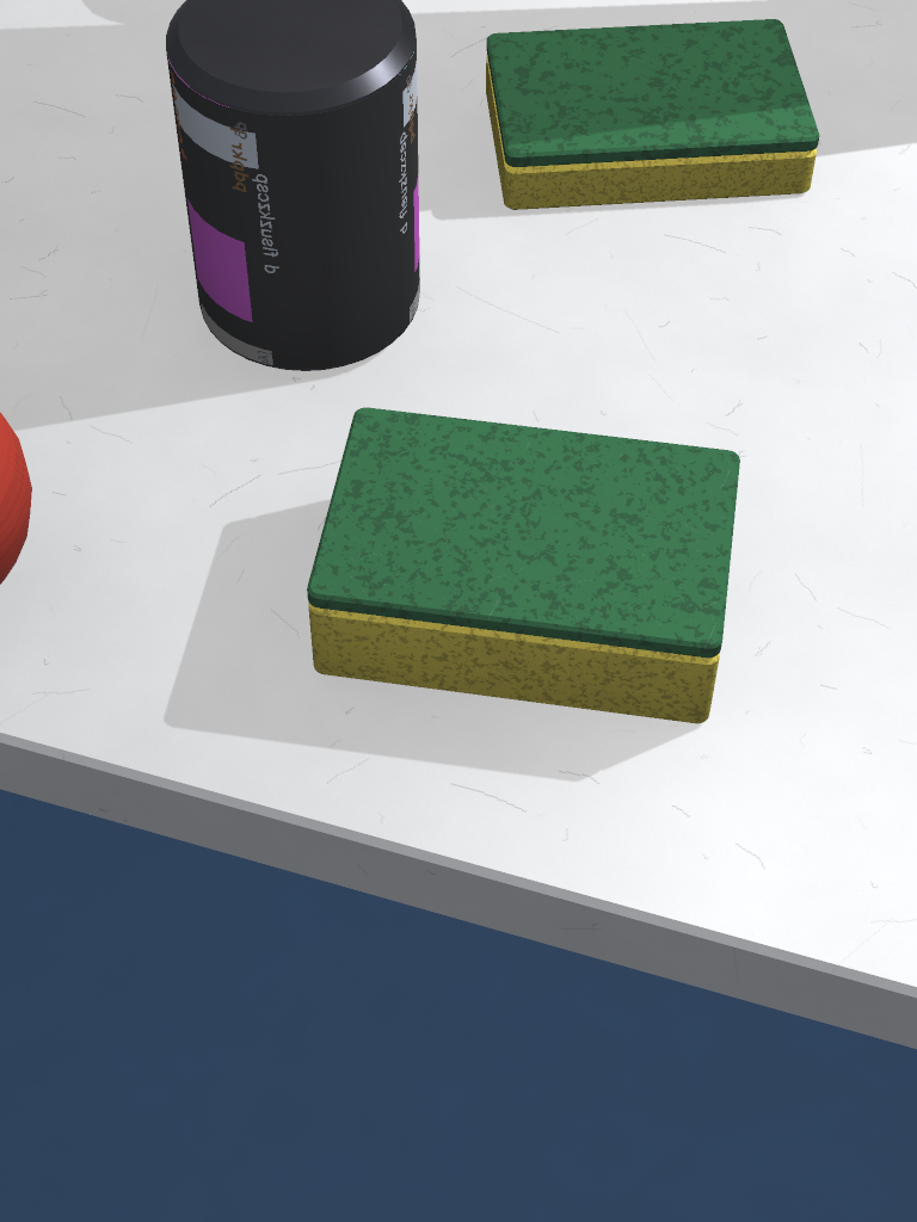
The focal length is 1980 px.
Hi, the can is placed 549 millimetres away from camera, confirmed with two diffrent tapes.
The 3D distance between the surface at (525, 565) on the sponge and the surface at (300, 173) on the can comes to 129 millimetres.
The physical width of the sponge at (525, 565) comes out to 107 millimetres.
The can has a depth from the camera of 549 millimetres.
